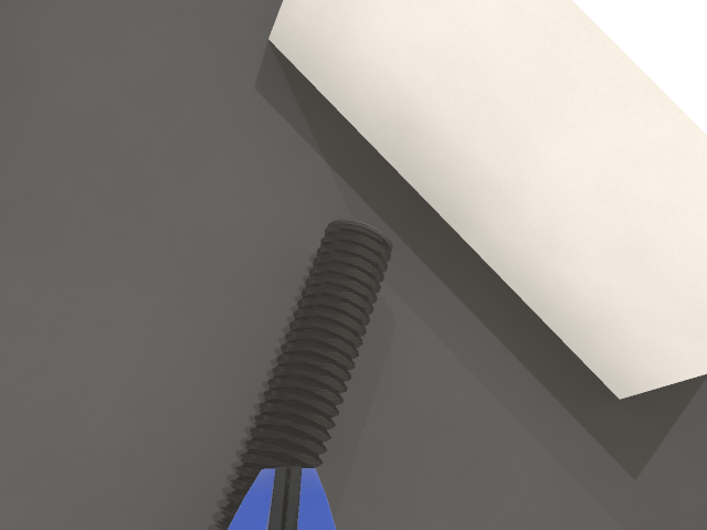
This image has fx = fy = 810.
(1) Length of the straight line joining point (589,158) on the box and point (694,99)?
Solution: My estimate is 3 centimeters.
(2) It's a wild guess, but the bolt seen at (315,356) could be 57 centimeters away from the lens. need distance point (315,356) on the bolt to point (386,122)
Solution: It's about 7.9 centimeters.
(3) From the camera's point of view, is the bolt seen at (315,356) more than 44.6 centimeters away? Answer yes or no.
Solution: no
